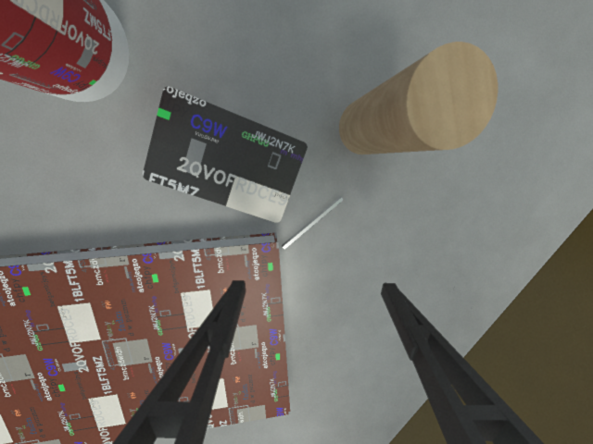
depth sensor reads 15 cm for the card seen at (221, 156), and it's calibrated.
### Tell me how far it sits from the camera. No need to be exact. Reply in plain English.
Relative to the camera, the card seen at (221, 156) sits at a depth of 15 cm.

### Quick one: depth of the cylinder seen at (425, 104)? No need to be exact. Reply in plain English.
The camera sees the cylinder seen at (425, 104) at a depth of 8 cm.

